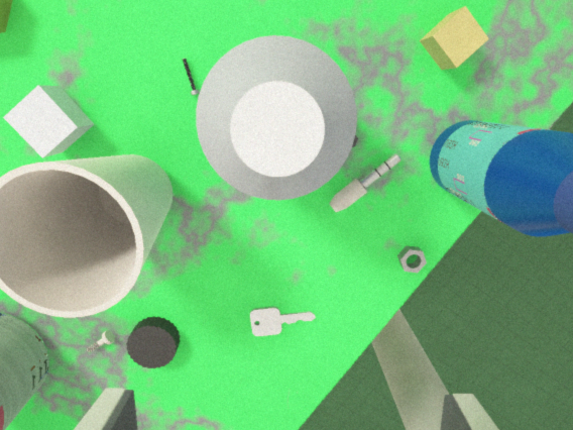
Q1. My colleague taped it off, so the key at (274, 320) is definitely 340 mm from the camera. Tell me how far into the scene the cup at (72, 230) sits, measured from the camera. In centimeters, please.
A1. The depth is 26.8 centimetres.

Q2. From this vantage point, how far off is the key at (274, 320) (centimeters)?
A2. It's 34 centimetres.

